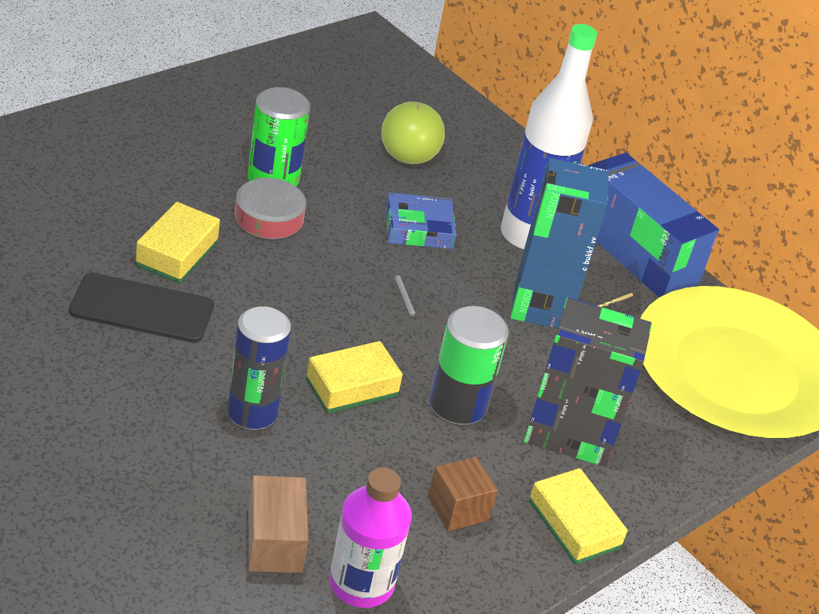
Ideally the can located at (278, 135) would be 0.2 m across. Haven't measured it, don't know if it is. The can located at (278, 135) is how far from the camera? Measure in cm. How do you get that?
True size ≈ 6.4 cm
Endpoints: (252, 132), (305, 139)
Size in the image = √((305 - 252)² + (139 - 132)²) = 53 px
Focal length ≈ 1520 px
Depth = focal length · true size / size in the image = 1520 · 6.4 / 53 = 183.5 cm
